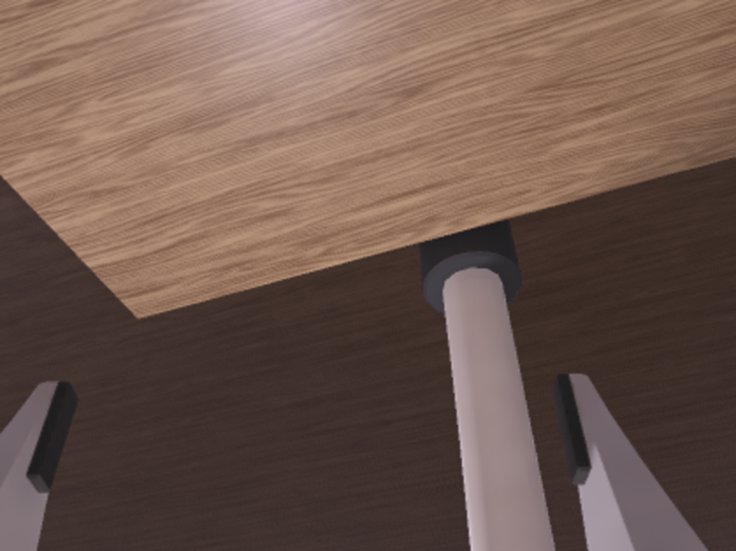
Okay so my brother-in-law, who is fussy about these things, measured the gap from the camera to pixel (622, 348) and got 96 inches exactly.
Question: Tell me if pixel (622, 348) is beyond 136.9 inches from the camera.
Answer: no

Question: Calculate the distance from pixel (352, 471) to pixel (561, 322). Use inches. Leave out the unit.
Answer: 46.5

